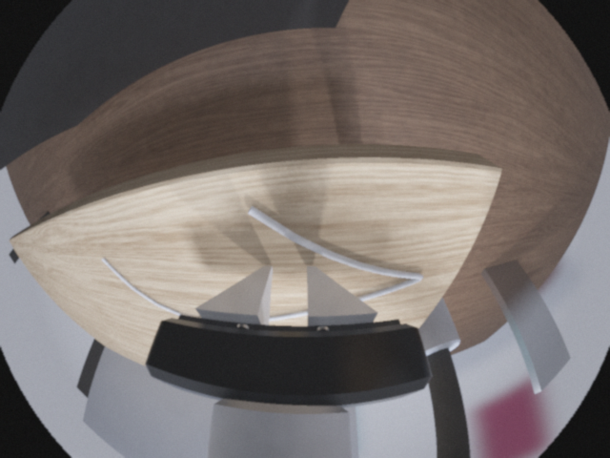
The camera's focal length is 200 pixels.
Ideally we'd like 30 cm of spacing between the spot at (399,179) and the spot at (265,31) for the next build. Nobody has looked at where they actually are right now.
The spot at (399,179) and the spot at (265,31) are 80 cm apart.
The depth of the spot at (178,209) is 10 cm.
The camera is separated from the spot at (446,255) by 12 cm.
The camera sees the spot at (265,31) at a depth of 47 cm.
